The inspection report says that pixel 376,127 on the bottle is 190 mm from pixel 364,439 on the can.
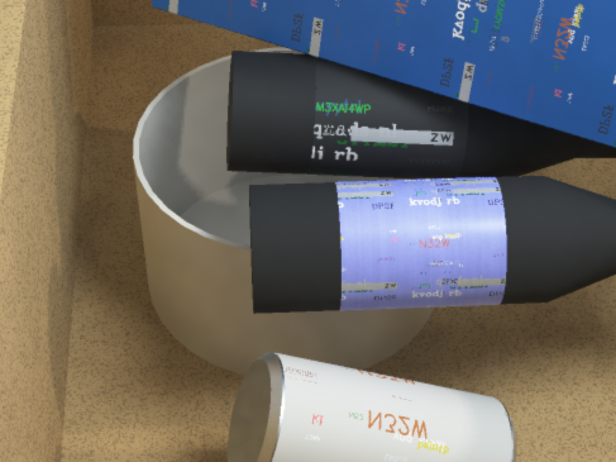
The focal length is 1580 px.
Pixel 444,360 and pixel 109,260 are 245 mm apart.
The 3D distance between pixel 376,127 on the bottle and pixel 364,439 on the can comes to 190 mm.
